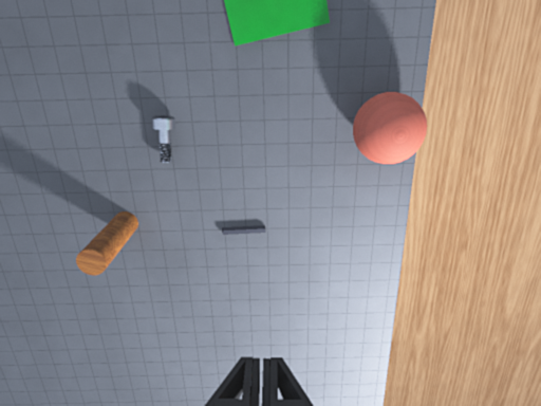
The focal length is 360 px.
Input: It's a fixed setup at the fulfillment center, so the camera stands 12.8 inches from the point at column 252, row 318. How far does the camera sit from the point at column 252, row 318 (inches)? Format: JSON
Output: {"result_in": 12.8}
